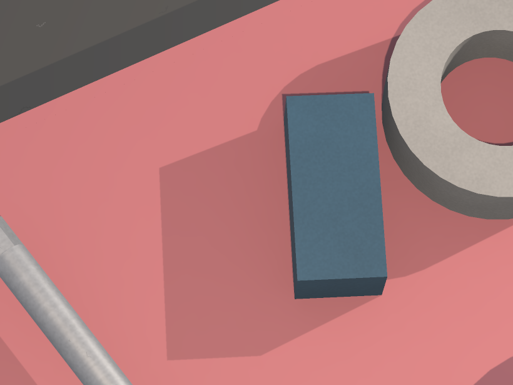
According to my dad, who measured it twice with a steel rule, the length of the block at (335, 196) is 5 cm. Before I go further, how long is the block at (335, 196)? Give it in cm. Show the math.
True span = 5.0 cm (as stated)
Answer: 5.0 cm
